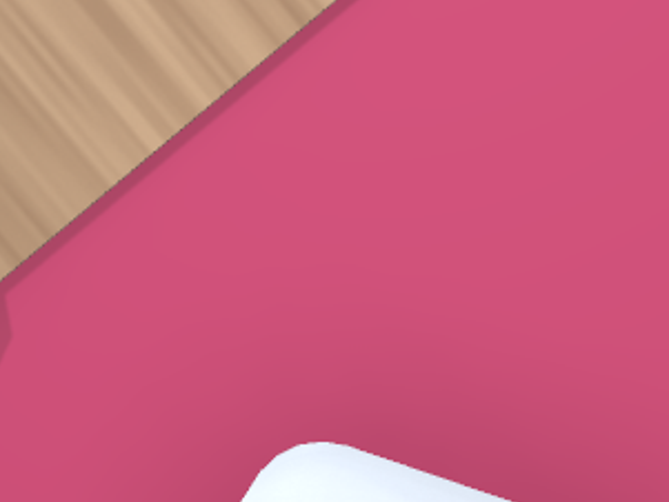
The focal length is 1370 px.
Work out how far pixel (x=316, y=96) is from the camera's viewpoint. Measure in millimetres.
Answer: 282 millimetres
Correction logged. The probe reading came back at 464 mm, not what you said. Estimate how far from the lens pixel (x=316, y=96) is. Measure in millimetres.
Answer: 464 millimetres
